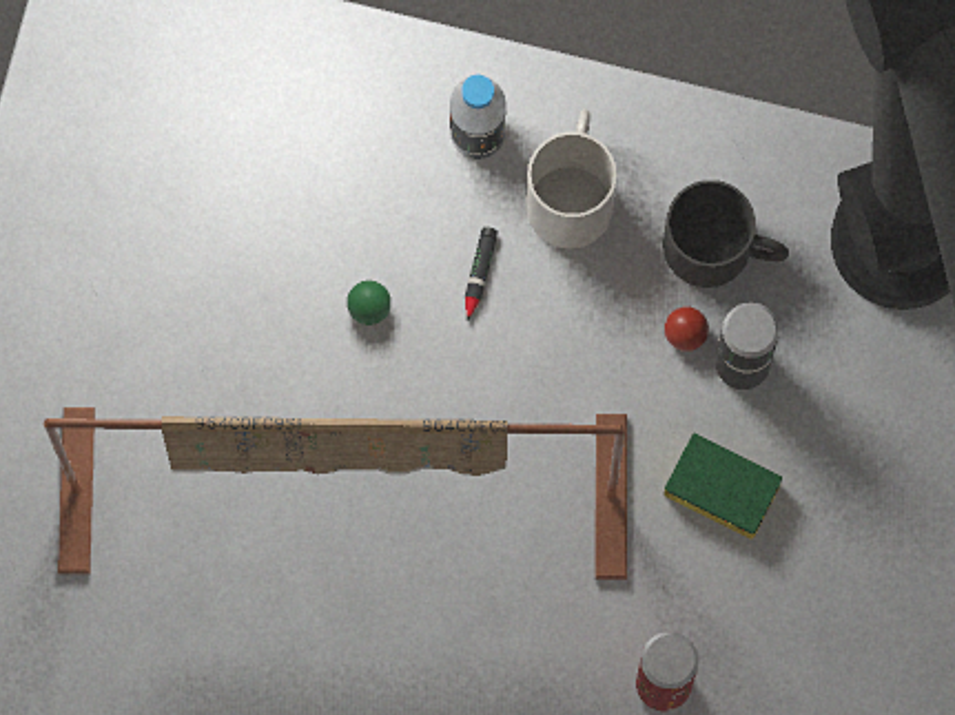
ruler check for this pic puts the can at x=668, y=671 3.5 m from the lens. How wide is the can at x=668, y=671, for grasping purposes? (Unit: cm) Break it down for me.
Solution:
Depth = 350.0 cm (from the question)
Endpoints: (641, 664), (692, 679)
Apparent size = √((692 - 641)² + (679 - 664)²) = 53 px
Focal length ≈ 4290 px
True size = depth × apparent size / focal length = 350.0 × 53 / 4290 = 4.3 cm
